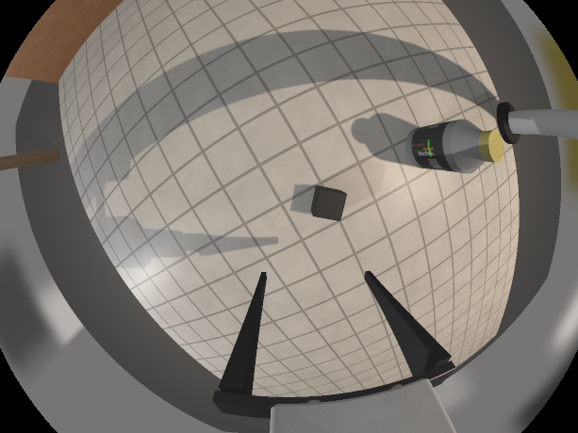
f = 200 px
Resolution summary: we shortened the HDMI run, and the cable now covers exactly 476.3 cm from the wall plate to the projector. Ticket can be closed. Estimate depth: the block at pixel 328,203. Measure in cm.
21.8cm
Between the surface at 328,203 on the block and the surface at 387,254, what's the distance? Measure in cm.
13.6cm
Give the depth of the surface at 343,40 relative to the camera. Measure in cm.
19cm
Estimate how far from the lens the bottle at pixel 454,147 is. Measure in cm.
13.8cm
